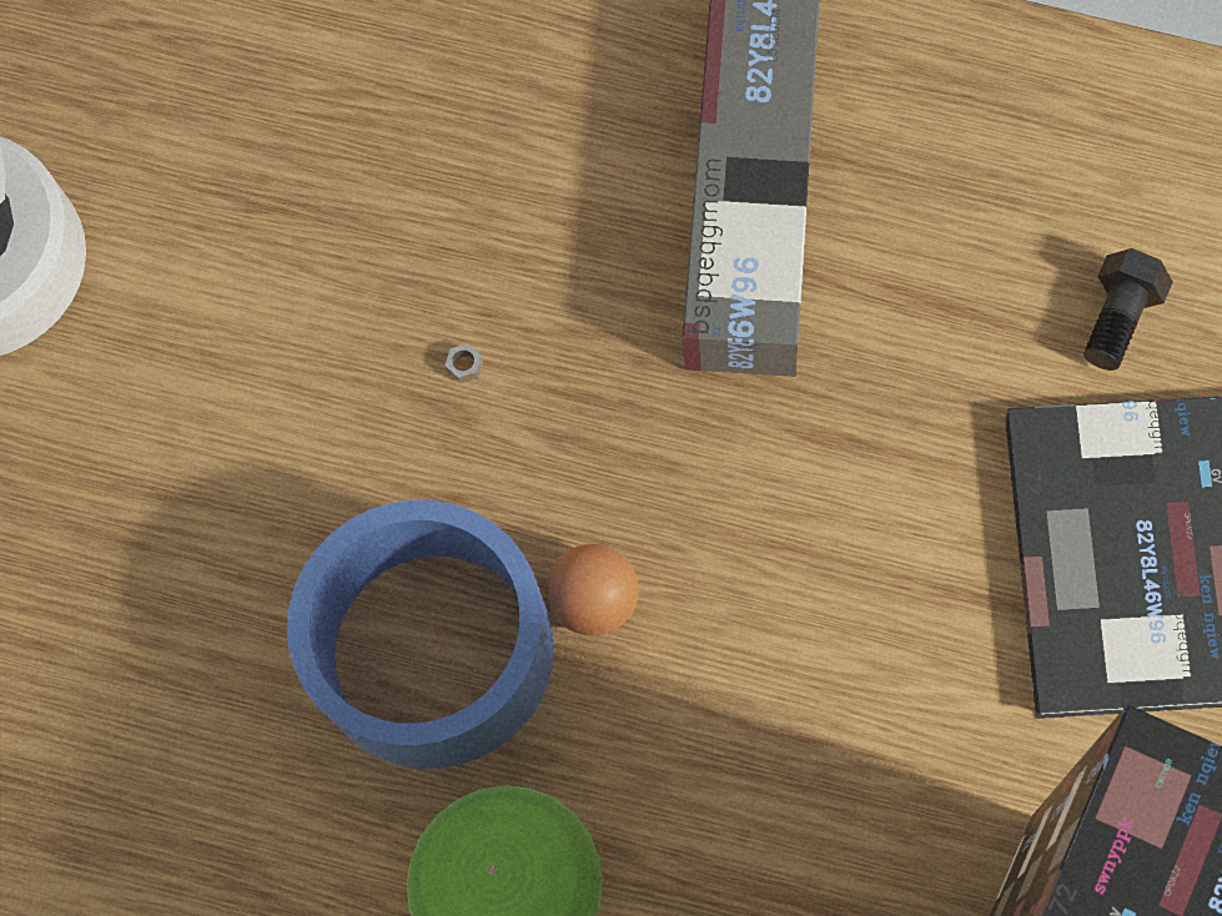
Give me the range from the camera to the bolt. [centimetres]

80 cm

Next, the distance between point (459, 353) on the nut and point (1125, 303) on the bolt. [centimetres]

27 cm

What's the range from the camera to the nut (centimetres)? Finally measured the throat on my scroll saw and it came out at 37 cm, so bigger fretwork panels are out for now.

81 cm

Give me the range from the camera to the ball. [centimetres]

75 cm

